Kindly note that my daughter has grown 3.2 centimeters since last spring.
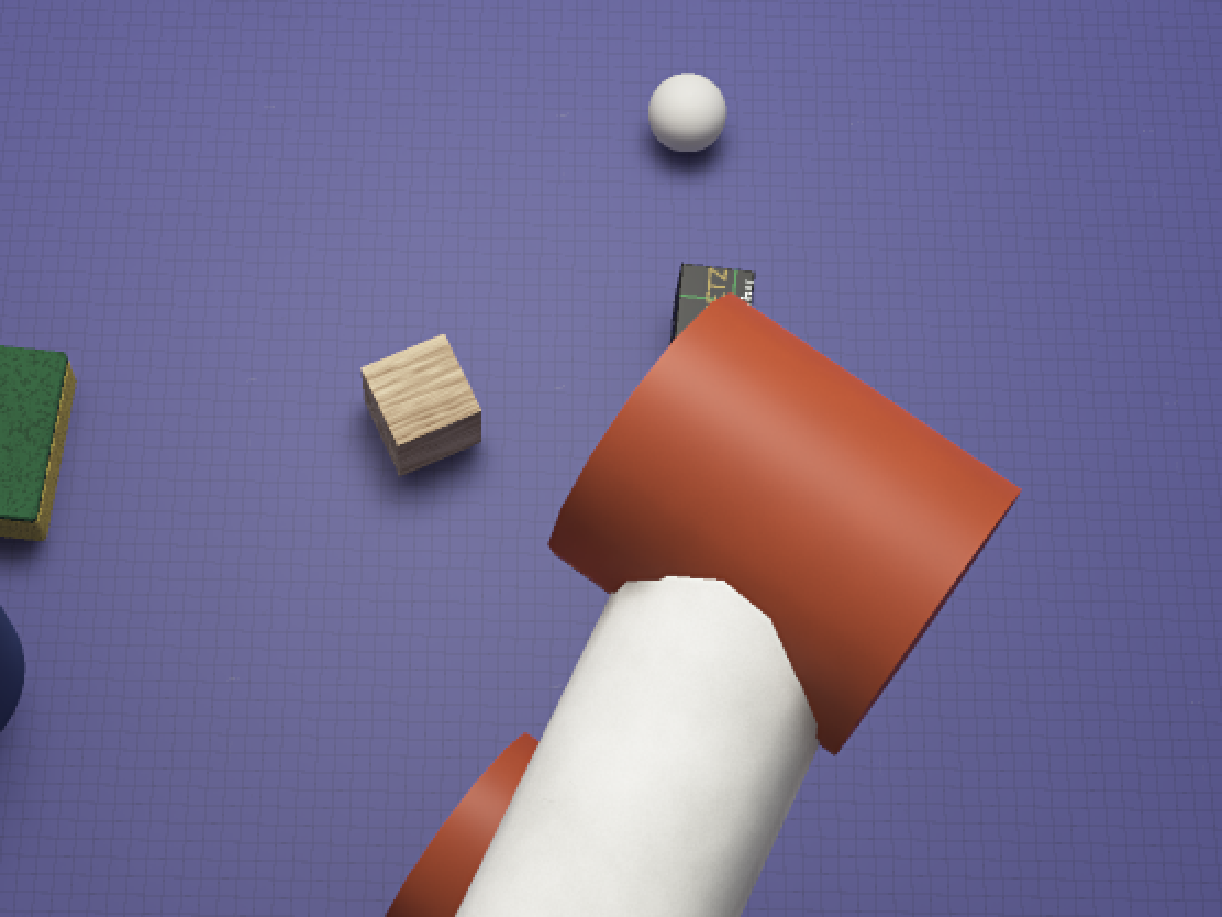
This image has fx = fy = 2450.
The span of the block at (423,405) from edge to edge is 4.7 centimeters.
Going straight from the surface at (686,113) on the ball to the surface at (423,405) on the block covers 20.6 centimeters.
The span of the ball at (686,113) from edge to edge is 3.9 centimeters.
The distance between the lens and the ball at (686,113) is 122.2 centimeters.
